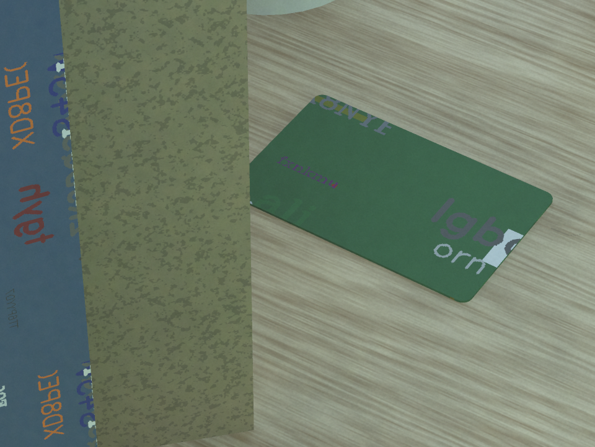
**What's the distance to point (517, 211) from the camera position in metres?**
0.742 m

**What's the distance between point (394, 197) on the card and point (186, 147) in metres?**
0.156 m

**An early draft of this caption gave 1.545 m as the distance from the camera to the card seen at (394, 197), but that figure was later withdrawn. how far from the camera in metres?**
0.747 m

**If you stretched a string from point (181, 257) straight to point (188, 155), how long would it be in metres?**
0.035 m

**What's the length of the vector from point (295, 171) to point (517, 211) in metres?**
0.069 m

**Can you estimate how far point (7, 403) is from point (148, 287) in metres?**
0.113 m

